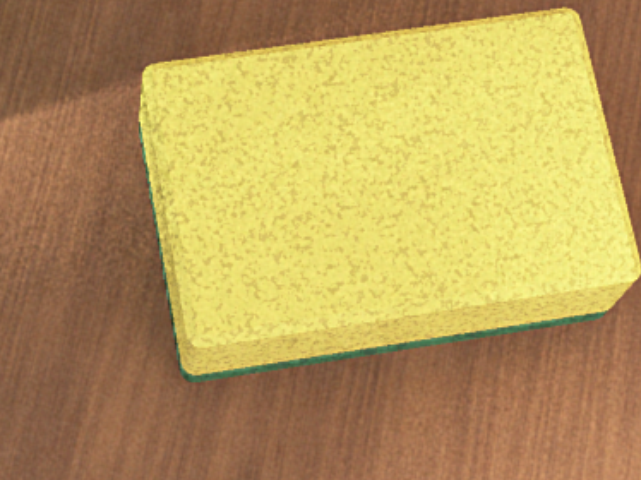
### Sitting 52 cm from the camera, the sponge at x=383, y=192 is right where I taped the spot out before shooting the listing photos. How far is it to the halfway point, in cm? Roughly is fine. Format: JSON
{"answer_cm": 26}

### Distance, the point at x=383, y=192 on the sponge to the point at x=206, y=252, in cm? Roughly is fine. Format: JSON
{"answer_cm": 5}

